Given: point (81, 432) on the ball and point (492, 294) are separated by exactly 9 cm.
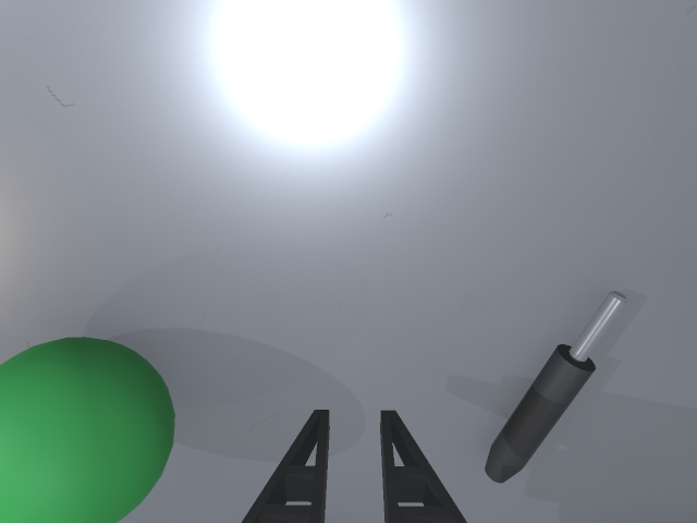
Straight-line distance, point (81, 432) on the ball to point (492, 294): 9 cm.
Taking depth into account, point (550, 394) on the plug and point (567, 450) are 3 cm apart.
